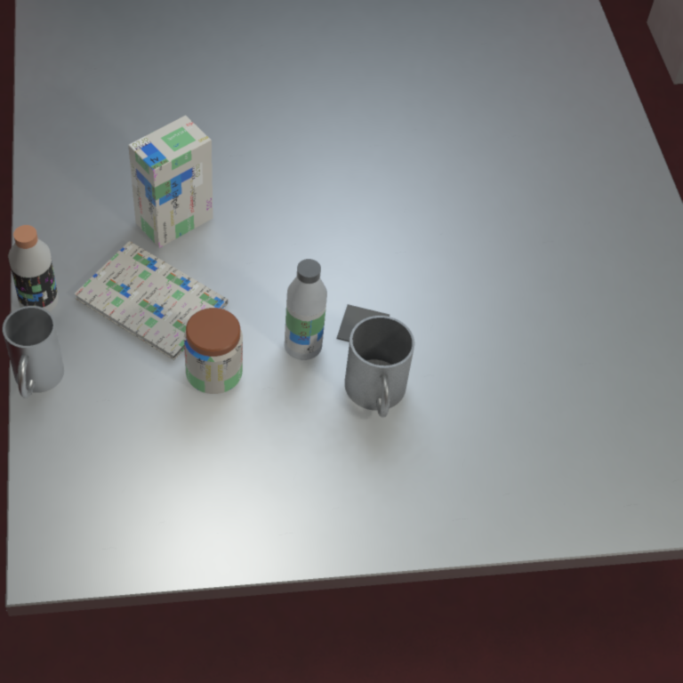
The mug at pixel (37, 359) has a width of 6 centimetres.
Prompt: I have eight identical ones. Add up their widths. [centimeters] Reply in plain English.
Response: That comes to 48 centimetres.

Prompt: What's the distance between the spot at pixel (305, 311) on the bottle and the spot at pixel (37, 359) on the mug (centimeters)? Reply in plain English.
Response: The Euclidean distance from the spot at pixel (305, 311) on the bottle to the spot at pixel (37, 359) on the mug measures 32 centimetres.

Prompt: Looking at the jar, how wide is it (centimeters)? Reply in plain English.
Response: Edge to edge, the jar spans 7 centimetres.

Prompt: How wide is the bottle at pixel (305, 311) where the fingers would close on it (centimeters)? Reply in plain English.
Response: The bottle at pixel (305, 311) has a width of 5 centimetres.

